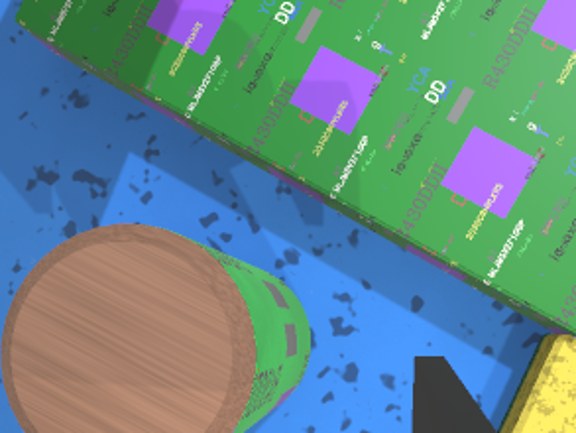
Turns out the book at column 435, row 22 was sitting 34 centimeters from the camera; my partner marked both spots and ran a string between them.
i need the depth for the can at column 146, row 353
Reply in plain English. The camera is separated from the can at column 146, row 353 by 21 centimeters.
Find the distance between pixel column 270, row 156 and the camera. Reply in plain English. In camera coordinates, pixel column 270, row 156 has a depth of 34.1 centimeters.
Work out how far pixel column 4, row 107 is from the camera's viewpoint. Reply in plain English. In camera coordinates, pixel column 4, row 107 has a depth of 40.5 centimeters.
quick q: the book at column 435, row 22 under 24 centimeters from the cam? No.
